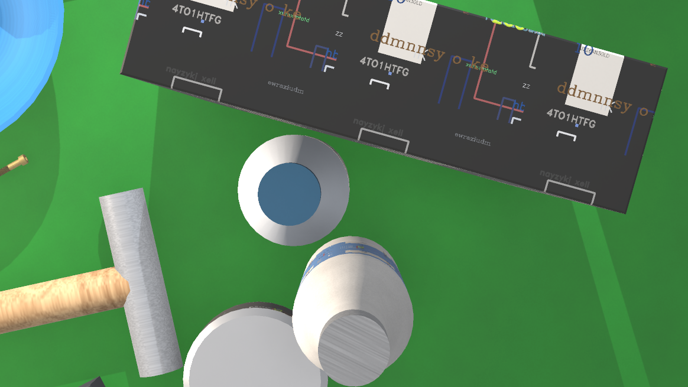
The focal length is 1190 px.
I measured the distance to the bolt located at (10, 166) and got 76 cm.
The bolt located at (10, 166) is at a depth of 76 cm.
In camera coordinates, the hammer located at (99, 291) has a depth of 74.1 cm.
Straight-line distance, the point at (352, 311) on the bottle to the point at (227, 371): 22 cm.
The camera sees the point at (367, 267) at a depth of 61.2 cm.
